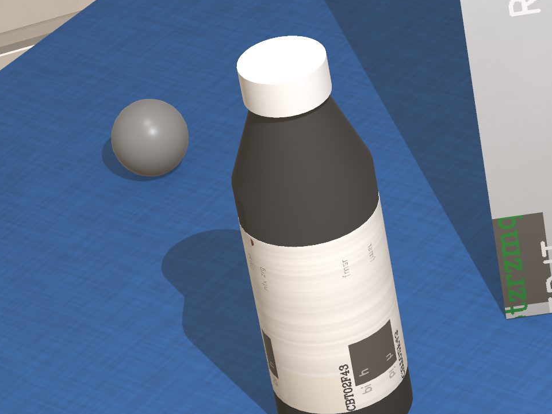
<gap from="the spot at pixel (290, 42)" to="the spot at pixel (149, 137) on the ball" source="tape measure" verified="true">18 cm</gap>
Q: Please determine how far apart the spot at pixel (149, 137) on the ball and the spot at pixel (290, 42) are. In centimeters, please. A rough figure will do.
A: 18 cm.
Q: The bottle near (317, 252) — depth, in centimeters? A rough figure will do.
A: ~88 cm.
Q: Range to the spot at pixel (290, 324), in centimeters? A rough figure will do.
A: ~90 cm.
